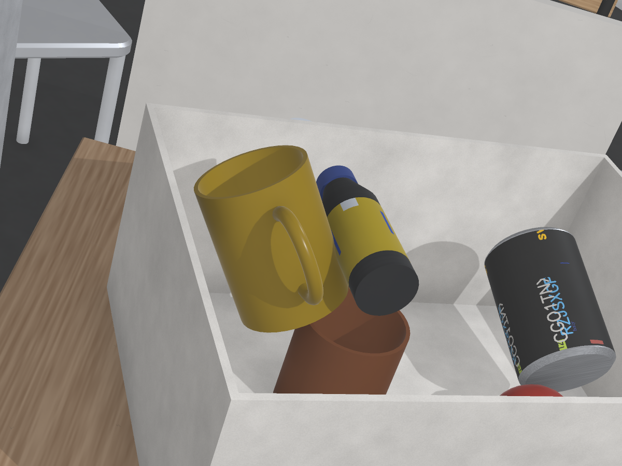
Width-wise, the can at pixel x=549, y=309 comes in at 2.8 in.
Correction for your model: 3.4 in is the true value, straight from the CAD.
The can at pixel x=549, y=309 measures 3.4 in across.
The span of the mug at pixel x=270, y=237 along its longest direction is 6.2 in.
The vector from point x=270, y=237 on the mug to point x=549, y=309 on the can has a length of 10.7 in.
